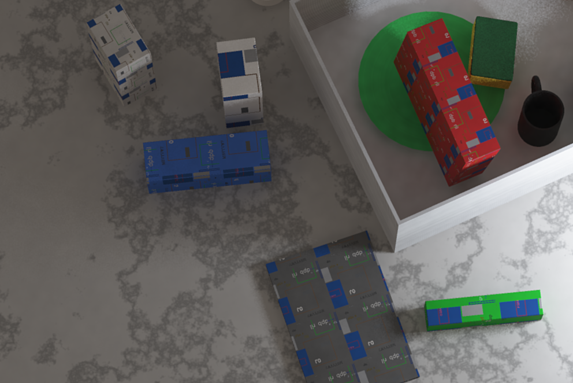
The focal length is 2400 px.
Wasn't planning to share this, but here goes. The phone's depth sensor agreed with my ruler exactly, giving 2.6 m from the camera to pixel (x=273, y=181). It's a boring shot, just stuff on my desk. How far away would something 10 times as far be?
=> That comes to 26 m.
